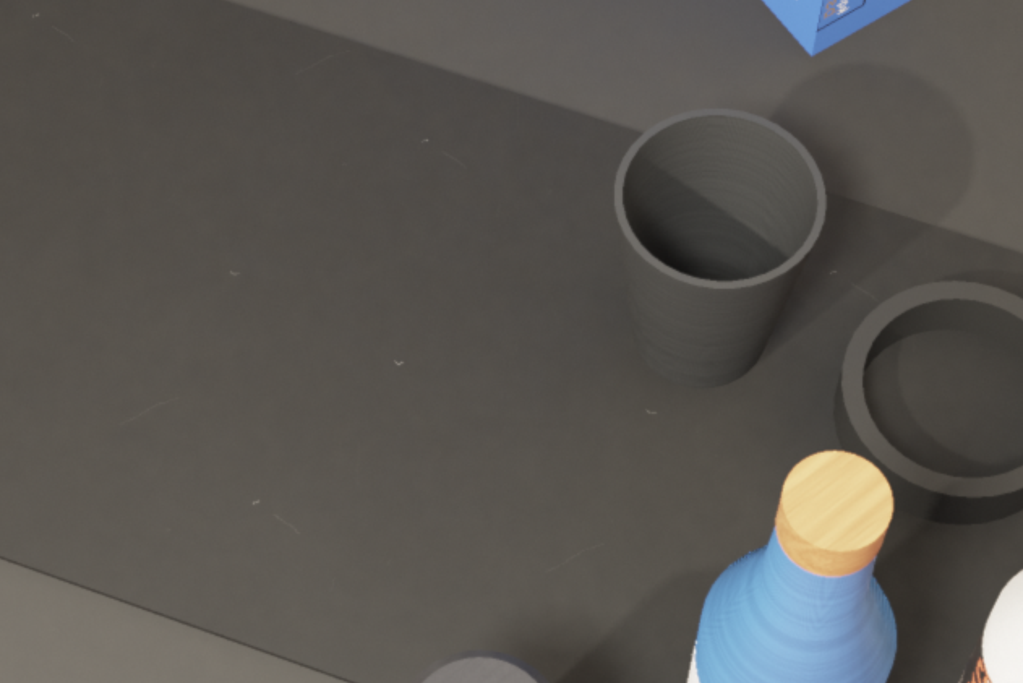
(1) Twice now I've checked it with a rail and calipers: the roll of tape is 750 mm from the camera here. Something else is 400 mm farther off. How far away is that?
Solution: 1150 mm
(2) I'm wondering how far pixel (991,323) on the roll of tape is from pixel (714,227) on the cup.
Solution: 91 mm
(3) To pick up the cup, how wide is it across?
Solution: 56 mm
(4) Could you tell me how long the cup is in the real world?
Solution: 83 mm
